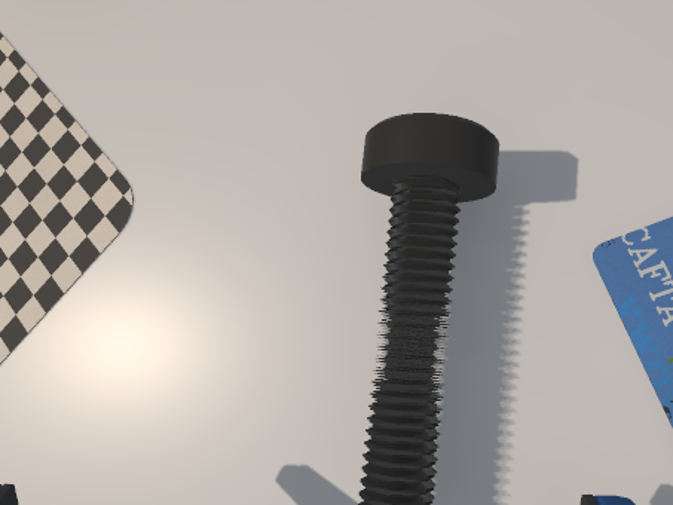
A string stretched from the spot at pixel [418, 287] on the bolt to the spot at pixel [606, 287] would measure 0.044 m.
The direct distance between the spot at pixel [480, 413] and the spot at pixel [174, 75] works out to 0.132 m.
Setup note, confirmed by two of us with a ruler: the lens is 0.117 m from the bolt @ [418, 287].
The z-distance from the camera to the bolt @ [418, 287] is 0.117 m.
